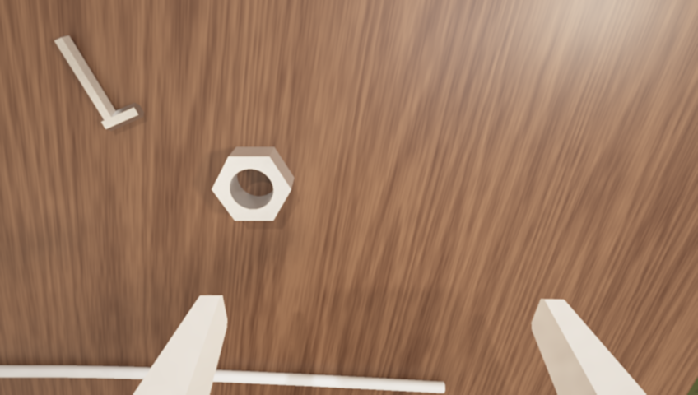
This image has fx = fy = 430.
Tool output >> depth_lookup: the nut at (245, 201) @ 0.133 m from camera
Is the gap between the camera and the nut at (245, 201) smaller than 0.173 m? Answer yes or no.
Yes

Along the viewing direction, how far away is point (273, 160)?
0.125 m

